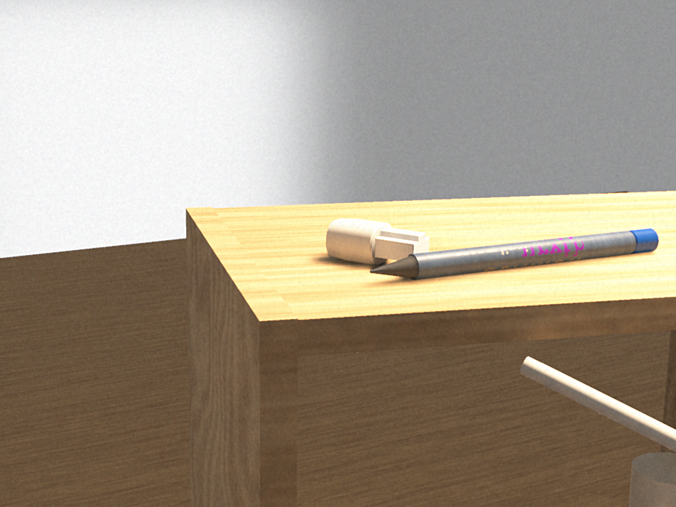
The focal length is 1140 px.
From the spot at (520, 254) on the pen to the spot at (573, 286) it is 2.5 cm.
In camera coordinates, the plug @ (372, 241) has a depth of 38.8 cm.
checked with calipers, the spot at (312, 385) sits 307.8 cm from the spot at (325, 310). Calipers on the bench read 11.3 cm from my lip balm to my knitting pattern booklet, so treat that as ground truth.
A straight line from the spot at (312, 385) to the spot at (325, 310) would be 307.8 cm long.
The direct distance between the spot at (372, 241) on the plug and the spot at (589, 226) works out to 11.7 cm.
